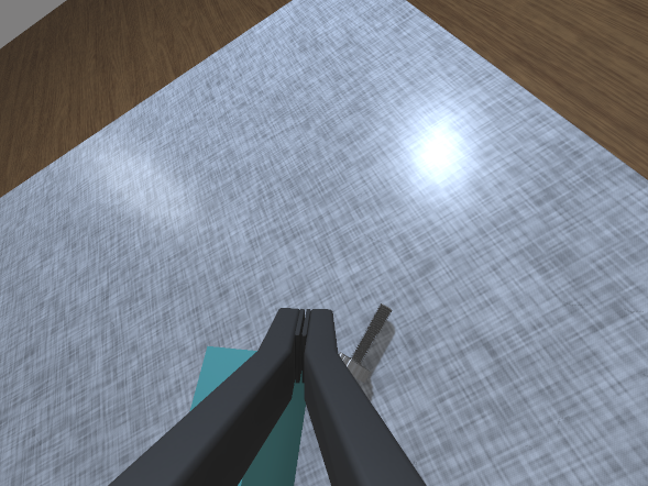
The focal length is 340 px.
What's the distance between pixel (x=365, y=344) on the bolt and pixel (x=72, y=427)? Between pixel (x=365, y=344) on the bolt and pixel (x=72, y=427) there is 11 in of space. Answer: 11 in
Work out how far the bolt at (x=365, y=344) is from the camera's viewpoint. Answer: 9 in
